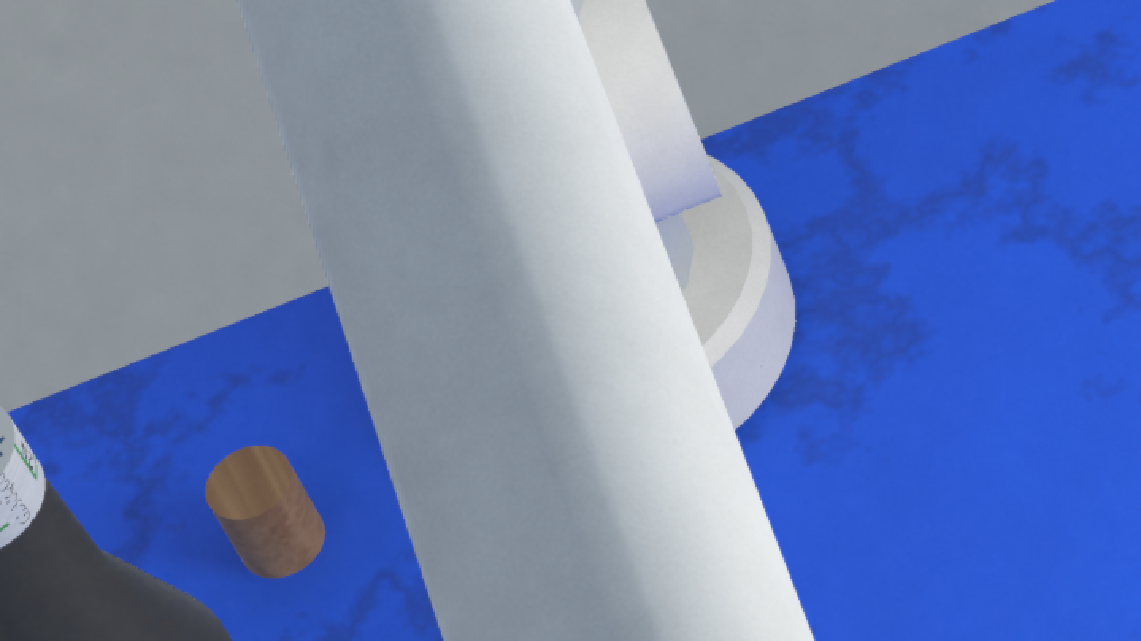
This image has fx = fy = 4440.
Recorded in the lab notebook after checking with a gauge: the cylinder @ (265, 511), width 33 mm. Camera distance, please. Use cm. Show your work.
True size = 3.3 cm (given)
Edge pixels: (225, 534), (304, 489)
Size in the image = sqrt((304 - 225)^2 + (534 - 489)^2) = 91 px
Distance from the camera = focal length * true size / size in the image = 4440 * 3.3 / 91 = 161.0 cm
